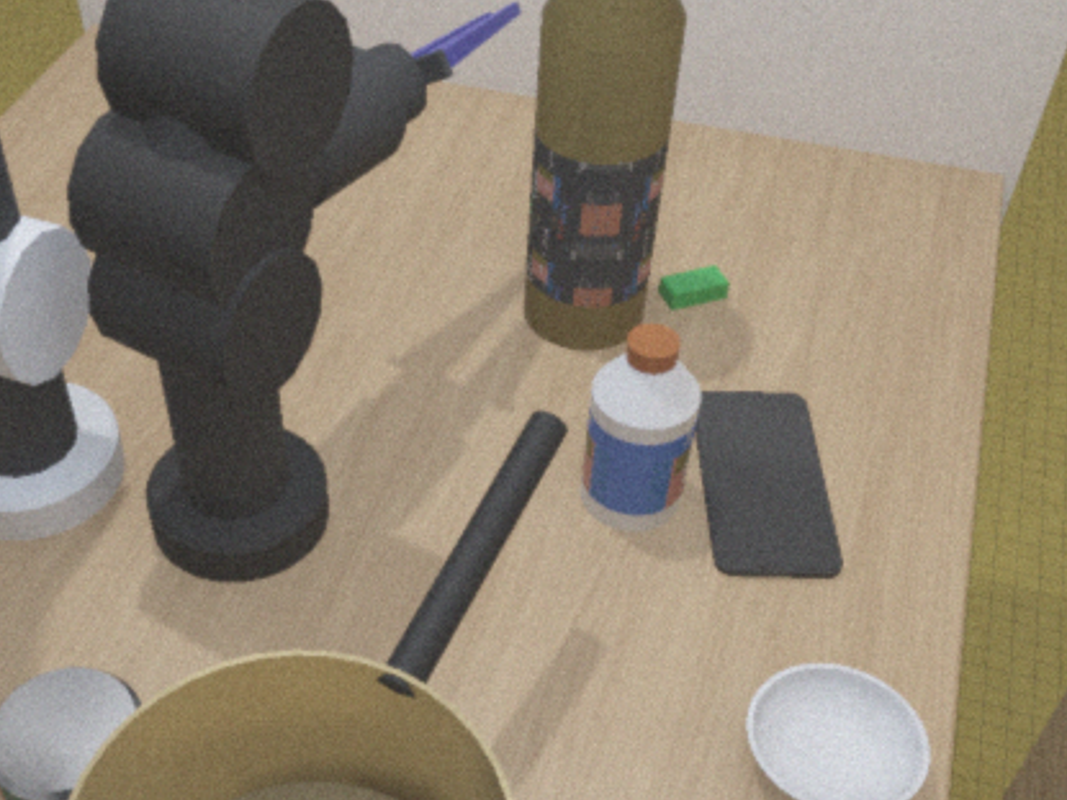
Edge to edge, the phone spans 3 in.
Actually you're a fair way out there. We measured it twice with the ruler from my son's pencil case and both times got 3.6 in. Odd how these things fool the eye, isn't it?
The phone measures 3.6 in across.
